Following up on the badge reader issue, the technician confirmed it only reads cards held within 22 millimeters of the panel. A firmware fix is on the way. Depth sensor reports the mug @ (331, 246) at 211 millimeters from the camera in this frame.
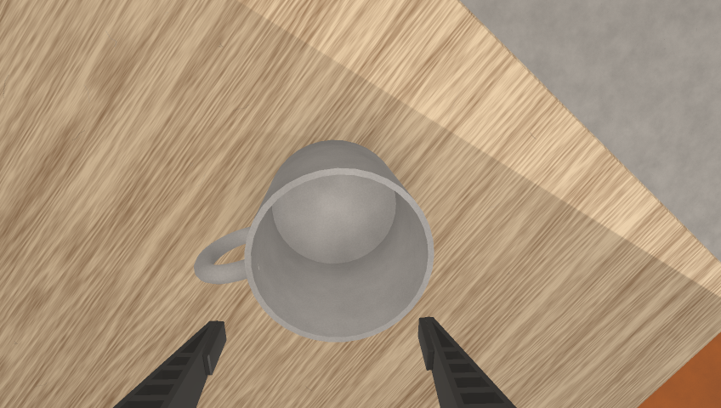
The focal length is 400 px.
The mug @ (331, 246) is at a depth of 211 millimeters.
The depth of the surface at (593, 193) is 220 millimeters.
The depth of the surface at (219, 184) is 199 millimeters.
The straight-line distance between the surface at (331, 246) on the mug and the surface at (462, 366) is 121 millimeters.
